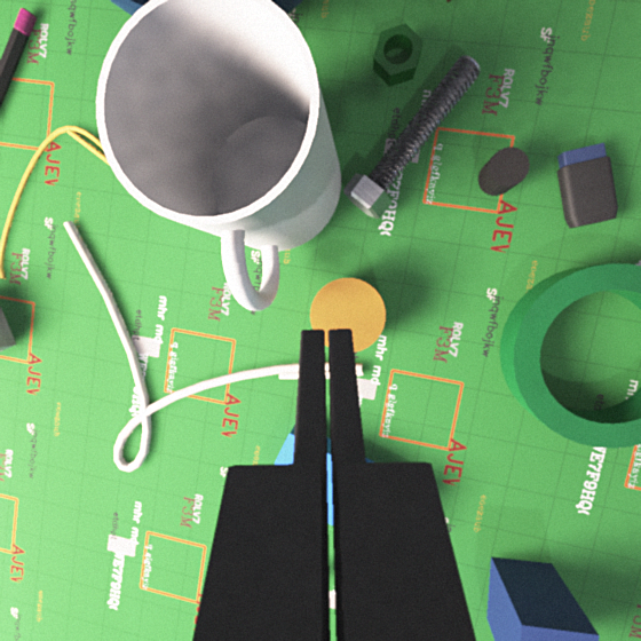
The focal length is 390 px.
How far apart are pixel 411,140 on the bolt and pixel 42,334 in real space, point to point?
roughly 0.29 m

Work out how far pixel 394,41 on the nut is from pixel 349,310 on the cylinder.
roughly 0.164 m

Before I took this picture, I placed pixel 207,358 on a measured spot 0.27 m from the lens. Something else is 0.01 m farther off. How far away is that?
0.28 m

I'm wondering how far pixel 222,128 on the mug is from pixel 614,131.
roughly 0.232 m

